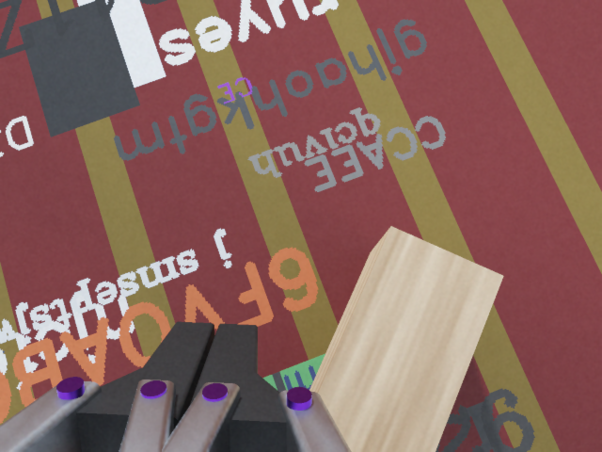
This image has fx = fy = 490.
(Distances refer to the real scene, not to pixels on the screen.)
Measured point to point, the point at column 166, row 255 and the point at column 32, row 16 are 10 centimetres apart.
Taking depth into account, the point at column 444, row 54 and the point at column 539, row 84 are 3.3 centimetres apart.
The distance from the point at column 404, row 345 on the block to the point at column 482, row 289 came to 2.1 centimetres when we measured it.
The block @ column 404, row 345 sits 10.6 centimetres from the camera.
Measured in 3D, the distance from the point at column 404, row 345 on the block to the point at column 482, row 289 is 2.1 centimetres.
